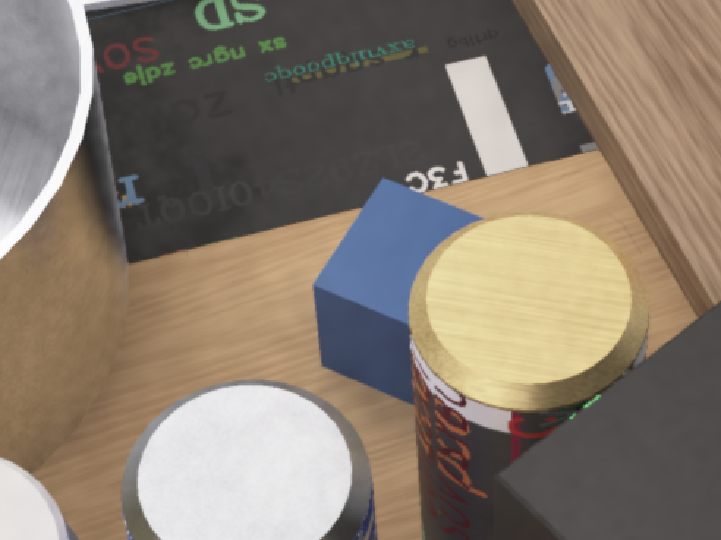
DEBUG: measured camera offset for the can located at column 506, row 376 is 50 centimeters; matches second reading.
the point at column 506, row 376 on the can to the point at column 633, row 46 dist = 20 centimeters
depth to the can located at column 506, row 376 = 50 centimeters
